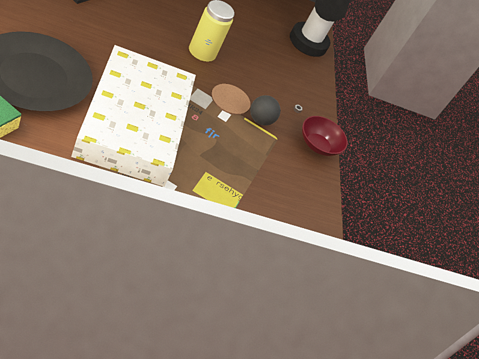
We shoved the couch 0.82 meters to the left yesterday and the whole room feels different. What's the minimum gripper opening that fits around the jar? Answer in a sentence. Edge to edge, the jar spans 0.07 meters.
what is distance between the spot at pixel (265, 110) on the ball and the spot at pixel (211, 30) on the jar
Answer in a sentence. As the crow flies, the spot at pixel (265, 110) on the ball to the spot at pixel (211, 30) on the jar is 0.24 meters.
